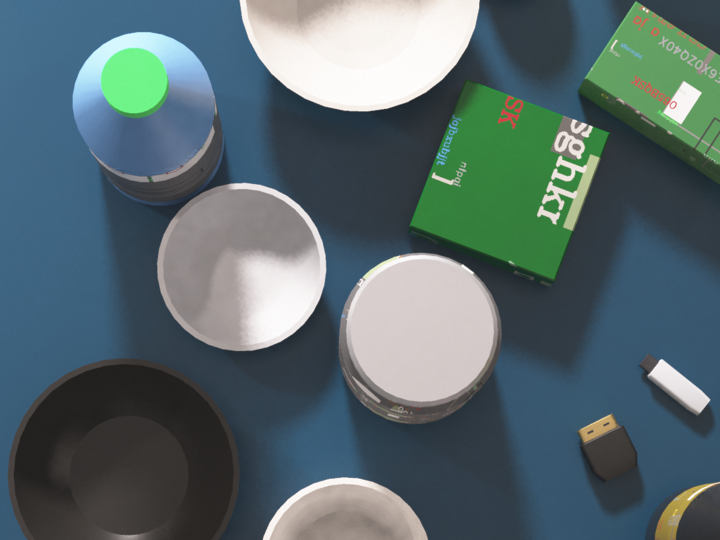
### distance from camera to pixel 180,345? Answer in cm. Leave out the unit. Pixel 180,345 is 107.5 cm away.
107.5

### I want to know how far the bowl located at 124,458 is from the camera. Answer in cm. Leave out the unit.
106.6

